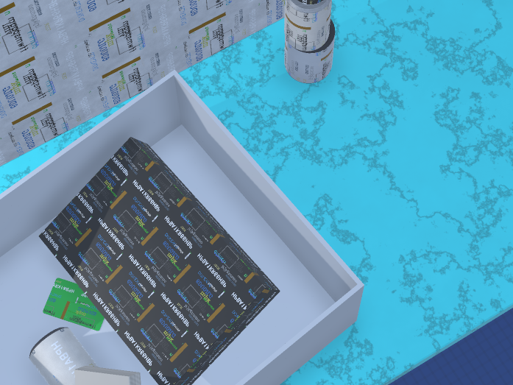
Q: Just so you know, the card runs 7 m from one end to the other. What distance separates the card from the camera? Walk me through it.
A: 7 m can't be right, so I'll go by the picture.
Real size ~ 7.3 cm
Endpoints: (49, 295), (98, 311)
Apparent size = sqrt((98 - 49)**2 + (311 - 295)**2) = 52 px
Focal length ~ 1240 px
Distance = focal length * real size / apparent size = 1240 * 7.3 / 52 = 174.1 cm
